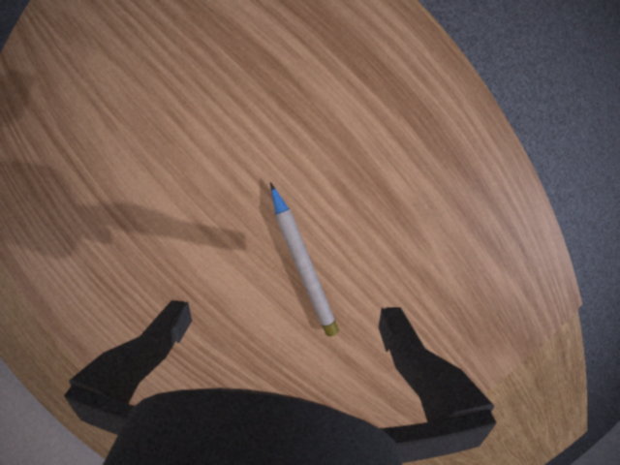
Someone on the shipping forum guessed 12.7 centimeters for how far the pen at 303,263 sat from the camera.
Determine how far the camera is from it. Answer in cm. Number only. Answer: 15.9
